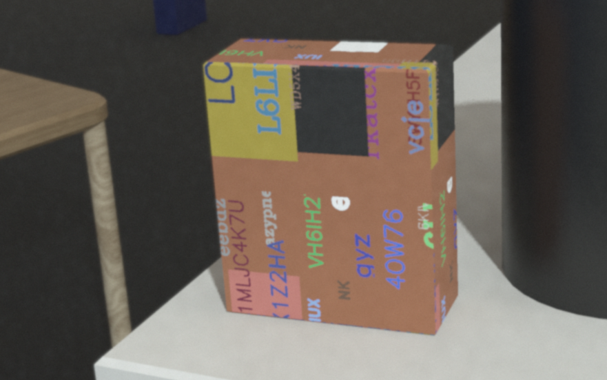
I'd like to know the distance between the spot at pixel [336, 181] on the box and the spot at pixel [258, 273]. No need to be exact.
0.04 m

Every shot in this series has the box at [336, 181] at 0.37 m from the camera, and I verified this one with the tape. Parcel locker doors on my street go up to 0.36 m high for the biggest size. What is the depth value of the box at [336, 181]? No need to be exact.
0.37 m

